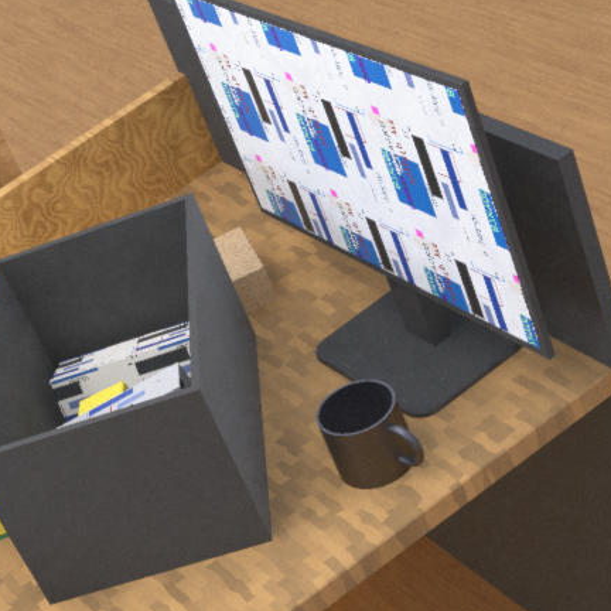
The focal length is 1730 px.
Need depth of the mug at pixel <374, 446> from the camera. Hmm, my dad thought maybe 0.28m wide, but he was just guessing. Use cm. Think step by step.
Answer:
Actual span ≈ 8.6 cm
Edges: (330, 452), (403, 416)
Apparent span = √((403 - 330)² + (452 - 416)²) = 81 px
Distance from the camera = focal length × actual span / apparent span = 1730 × 8.6 / 81 = 183.7 cm
